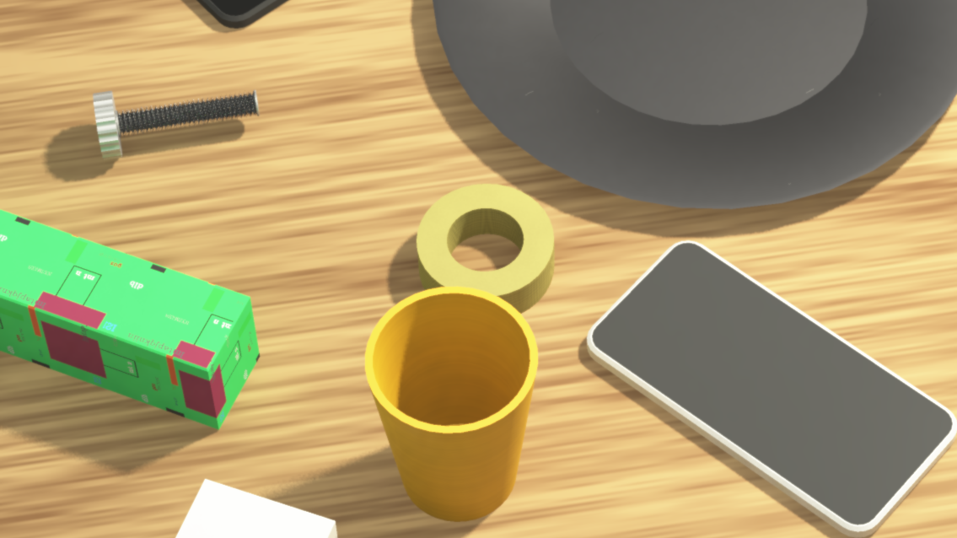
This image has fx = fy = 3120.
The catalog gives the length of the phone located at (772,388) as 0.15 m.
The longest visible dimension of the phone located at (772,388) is 0.15 m.
